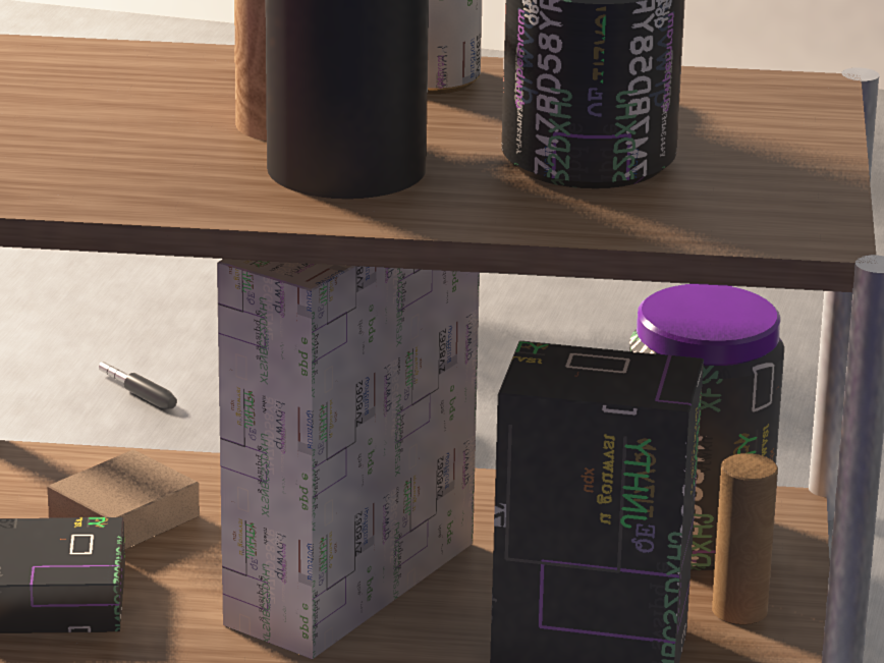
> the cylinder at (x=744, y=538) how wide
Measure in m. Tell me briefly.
About 0.03 metres across.
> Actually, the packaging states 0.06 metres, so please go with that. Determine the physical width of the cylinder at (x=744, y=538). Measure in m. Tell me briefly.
0.06 metres
